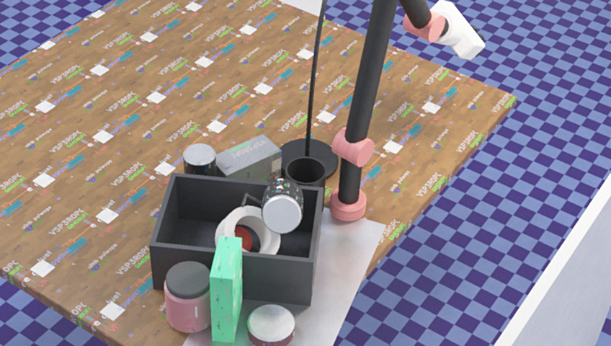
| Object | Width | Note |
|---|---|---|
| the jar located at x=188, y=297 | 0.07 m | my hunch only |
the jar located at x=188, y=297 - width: 0.08 m.
